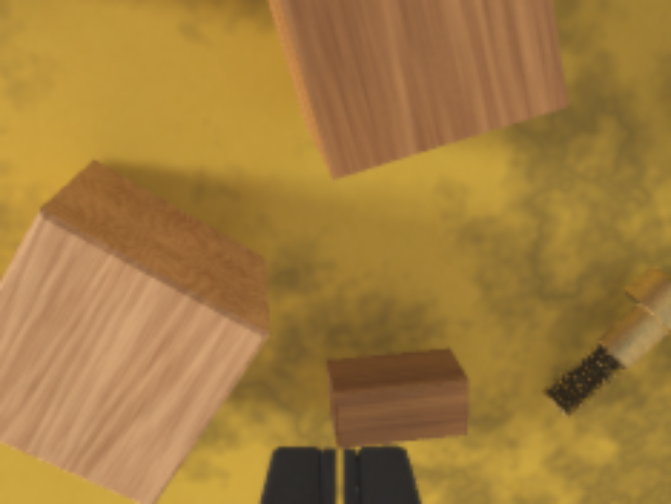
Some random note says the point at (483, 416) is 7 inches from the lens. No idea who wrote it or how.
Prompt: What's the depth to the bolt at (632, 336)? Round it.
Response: 8 inches

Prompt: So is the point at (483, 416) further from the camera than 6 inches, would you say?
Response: Yep

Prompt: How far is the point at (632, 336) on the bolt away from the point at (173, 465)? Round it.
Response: 5 inches

